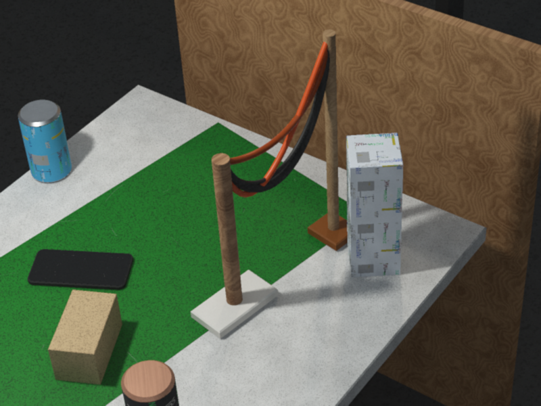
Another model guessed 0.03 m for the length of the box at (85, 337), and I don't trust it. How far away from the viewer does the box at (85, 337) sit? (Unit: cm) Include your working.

Real size ≈ 12.7 cm
Edges: (69, 380), (101, 292)
Apparent size = sqrt((101 - 69)^2 + (380 - 292)^2) = 94 px
Focal length ≈ 1250 px
Distance = focal length * real size / apparent size = 1250 * 12.7 / 94 = 168.9 cm
